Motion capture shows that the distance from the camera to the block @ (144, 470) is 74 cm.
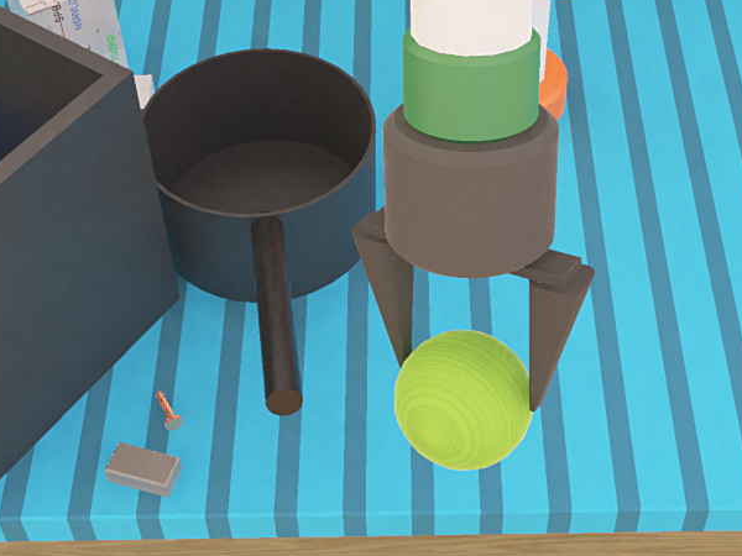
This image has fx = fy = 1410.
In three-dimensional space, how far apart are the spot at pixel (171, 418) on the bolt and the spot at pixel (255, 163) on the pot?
20 cm.
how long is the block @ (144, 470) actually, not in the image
3.7 cm.
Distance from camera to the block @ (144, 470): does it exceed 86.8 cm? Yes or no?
No.
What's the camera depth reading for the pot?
90.3 cm.
